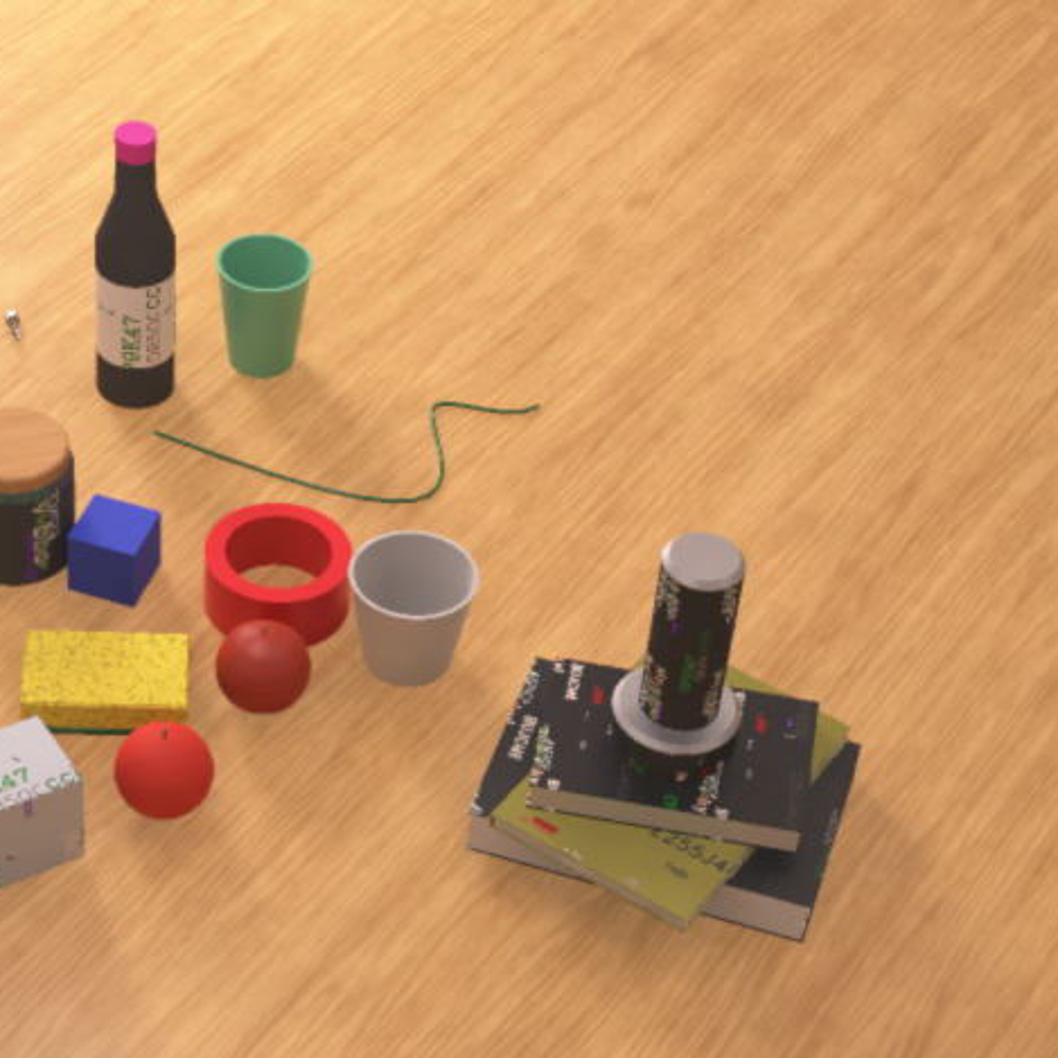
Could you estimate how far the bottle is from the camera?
About 223 cm
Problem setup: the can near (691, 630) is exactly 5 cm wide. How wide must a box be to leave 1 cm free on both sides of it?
7 cm
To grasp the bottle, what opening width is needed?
About 6 cm
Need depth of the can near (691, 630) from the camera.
About 186 cm
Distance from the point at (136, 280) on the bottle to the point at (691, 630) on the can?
About 56 cm
